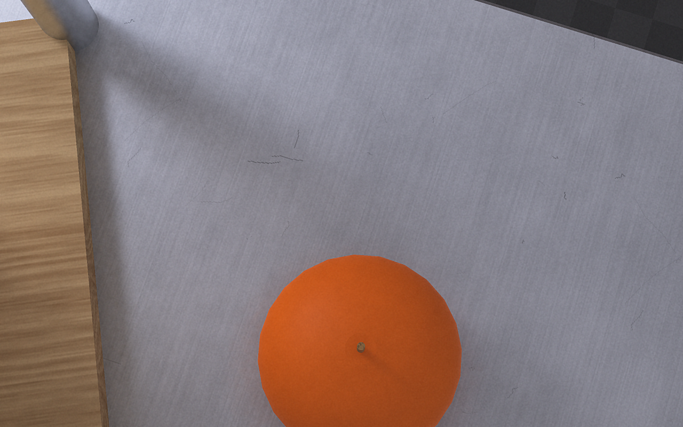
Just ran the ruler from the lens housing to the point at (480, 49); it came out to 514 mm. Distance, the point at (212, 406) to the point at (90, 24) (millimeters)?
176
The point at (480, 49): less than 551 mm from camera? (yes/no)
yes
